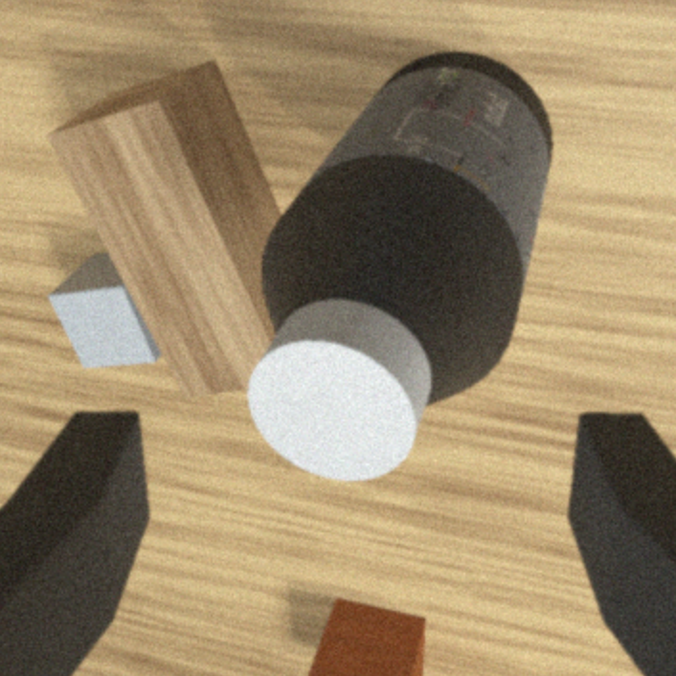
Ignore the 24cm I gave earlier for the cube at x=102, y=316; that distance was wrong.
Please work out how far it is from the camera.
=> Roughly 28.6cm.
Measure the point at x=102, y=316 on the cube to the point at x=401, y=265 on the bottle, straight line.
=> roughly 15.6cm
